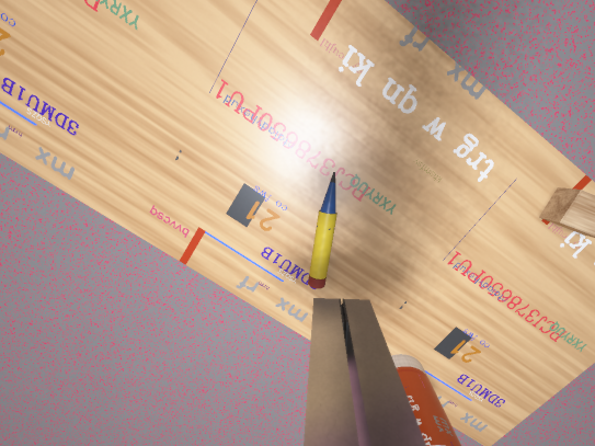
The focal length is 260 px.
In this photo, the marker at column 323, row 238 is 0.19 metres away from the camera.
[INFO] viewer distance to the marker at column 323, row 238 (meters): 0.19
